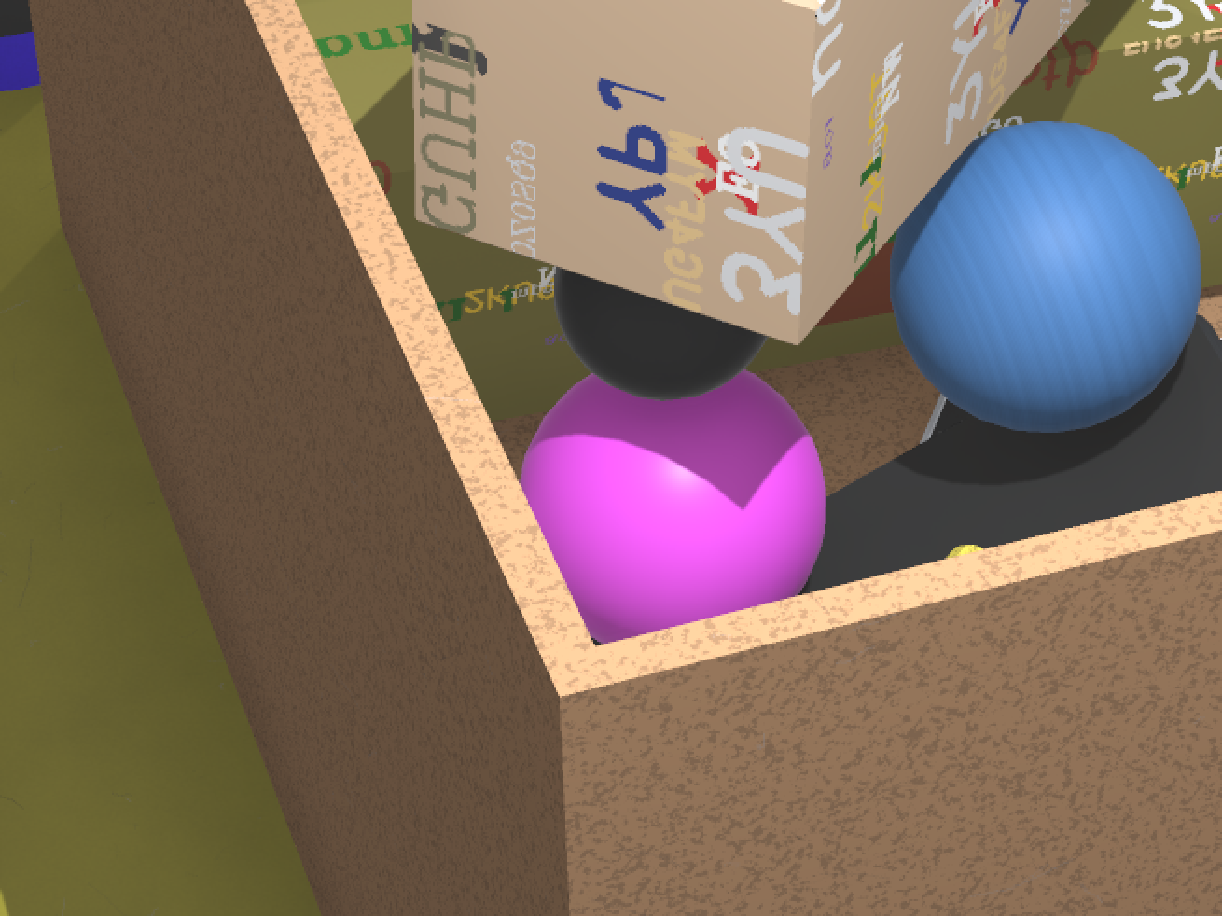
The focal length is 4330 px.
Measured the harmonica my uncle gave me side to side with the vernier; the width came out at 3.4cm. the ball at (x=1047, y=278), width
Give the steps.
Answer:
Depth ~ 77.8 cm
Edge pixels: (935, 183), (1163, 376)
Size in the image = sqrt((1163 - 935)**2 + (376 - 183)**2) = 299 px
Physical size = depth * size in the image / focal length = 77.8 * 299 / 4330 = 5.4 cm
